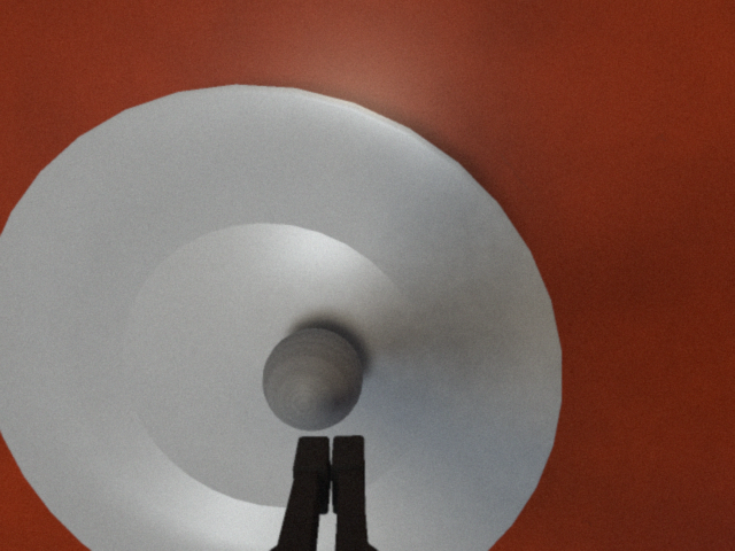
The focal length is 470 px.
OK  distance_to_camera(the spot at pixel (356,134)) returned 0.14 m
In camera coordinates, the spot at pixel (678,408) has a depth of 0.172 m.
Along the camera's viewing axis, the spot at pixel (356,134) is 0.14 m out.
